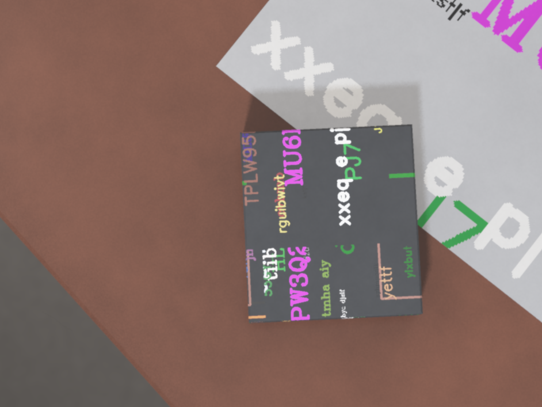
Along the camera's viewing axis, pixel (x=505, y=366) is 0.695 metres out.
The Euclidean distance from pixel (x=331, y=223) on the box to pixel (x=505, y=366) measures 0.103 metres.
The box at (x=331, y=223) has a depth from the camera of 0.671 metres.
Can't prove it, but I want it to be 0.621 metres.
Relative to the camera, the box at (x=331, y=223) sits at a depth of 0.671 metres.
